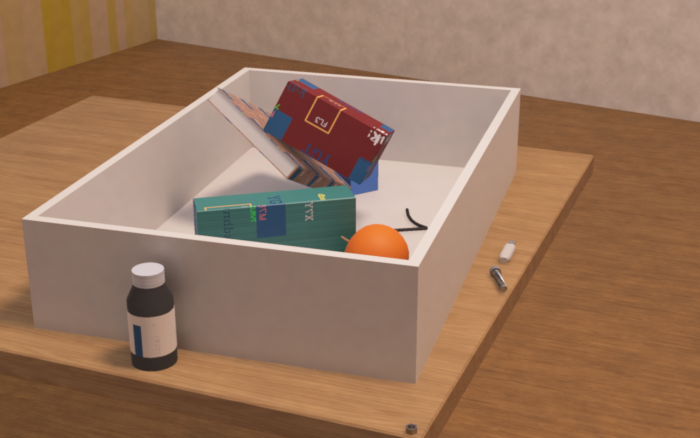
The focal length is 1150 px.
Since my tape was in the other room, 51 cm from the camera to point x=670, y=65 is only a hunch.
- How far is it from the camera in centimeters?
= 402.3
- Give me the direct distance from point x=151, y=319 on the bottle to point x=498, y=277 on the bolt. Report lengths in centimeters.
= 39.7
